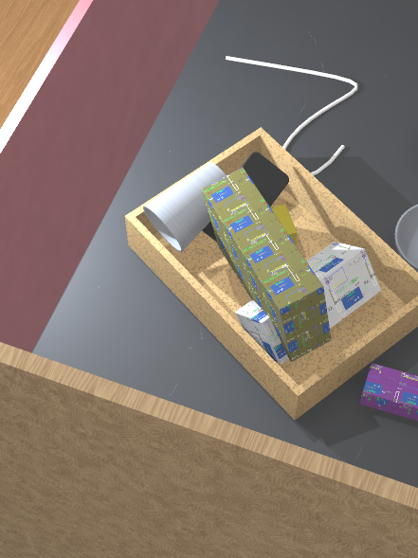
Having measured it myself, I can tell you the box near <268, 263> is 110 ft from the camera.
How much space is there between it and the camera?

That 110 ft doesn't fit this picture. I'd estimate 4.9 ft.

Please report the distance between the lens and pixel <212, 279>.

5.6 ft.

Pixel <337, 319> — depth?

5.3 ft.

